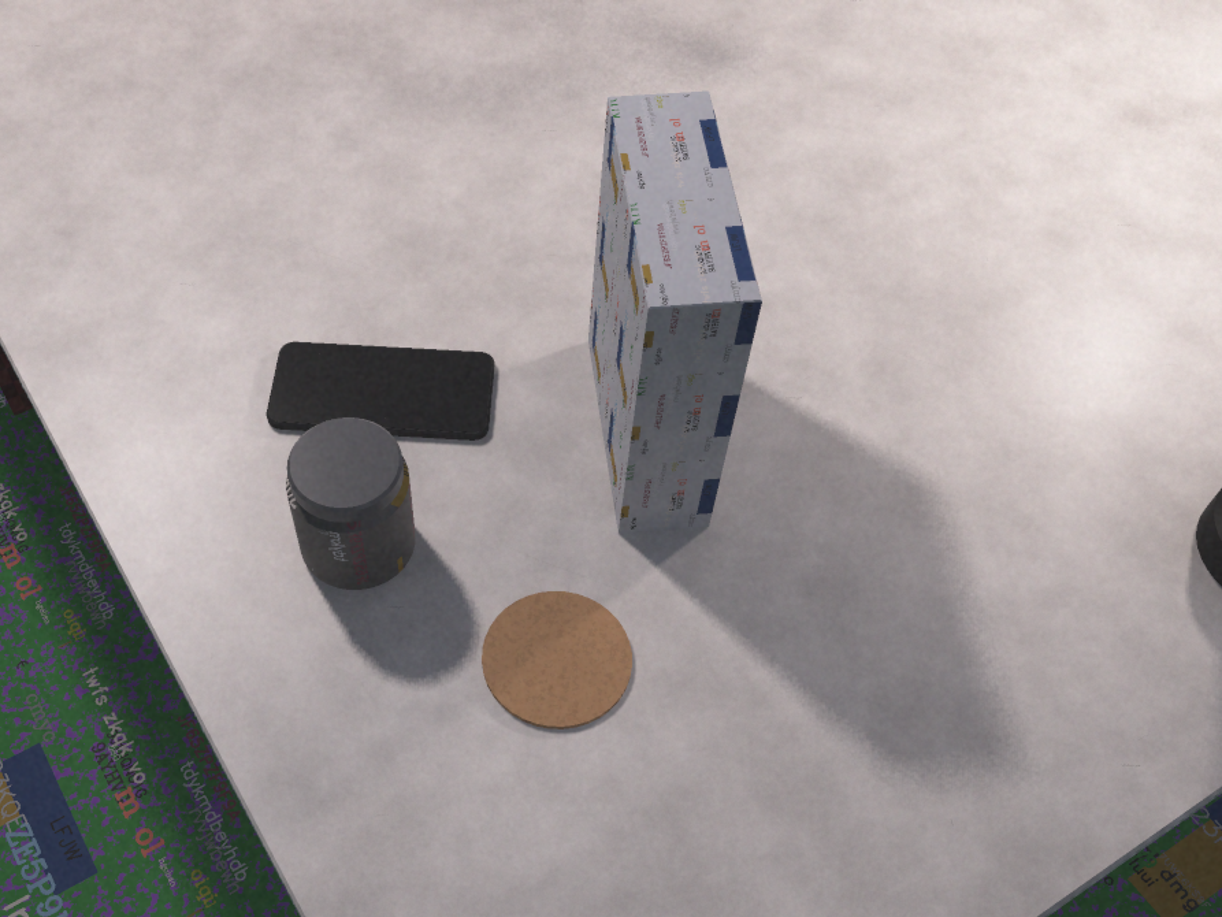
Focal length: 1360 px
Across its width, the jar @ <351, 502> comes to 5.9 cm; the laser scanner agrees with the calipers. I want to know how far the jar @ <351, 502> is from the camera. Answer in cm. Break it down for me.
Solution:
Physical size = 5.9 cm (as stated)
Edges: (293, 517), (409, 489)
Apparent size = sqrt((409 - 293)^2 + (517 - 489)^2) = 119 px
Distance = focal length * physical size / apparent size = 1360 * 5.9 / 119 = 67.4 cm
